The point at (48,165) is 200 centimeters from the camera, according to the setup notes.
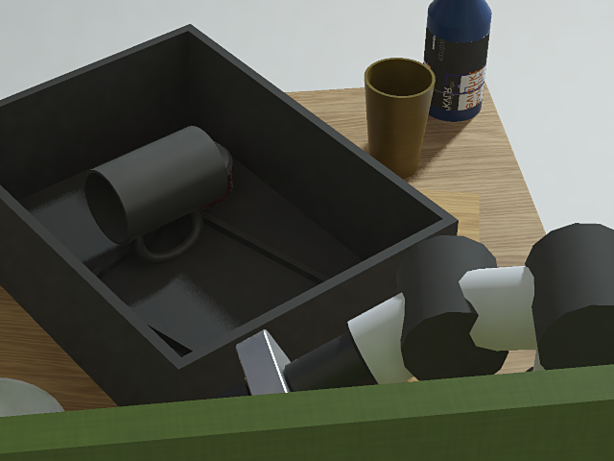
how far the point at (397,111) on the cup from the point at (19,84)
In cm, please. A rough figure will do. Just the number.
202
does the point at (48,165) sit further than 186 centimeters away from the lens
Yes.
